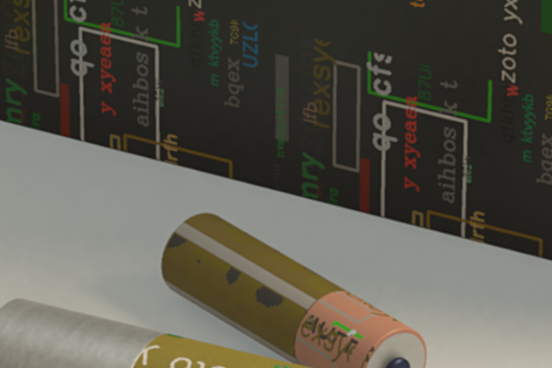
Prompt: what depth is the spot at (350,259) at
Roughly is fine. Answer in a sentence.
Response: The depth at the spot at (350,259) is 77 cm.

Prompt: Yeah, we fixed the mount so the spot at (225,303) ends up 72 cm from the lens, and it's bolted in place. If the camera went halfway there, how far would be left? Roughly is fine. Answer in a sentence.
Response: That comes to 36 cm.

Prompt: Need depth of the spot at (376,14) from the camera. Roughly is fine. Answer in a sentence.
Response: The spot at (376,14) sits 74 cm from the camera.

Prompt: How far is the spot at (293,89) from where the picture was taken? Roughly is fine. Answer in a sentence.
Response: Along the camera's viewing axis, the spot at (293,89) is 76 cm out.

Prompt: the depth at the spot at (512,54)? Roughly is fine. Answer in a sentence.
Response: The camera is separated from the spot at (512,54) by 73 cm.

